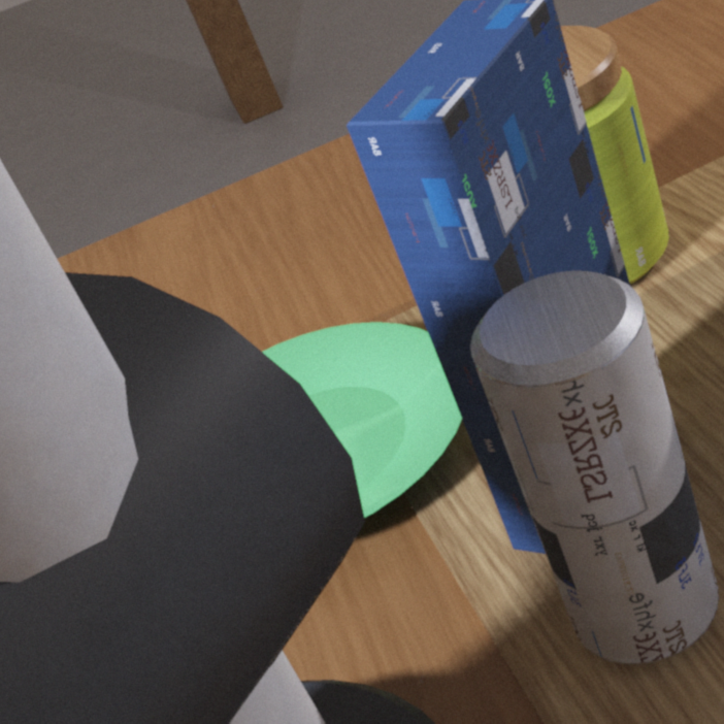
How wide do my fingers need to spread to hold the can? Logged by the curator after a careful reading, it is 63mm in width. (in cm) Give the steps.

Actual size = 6.3 cm (your figure)
Answer: 6.3 cm
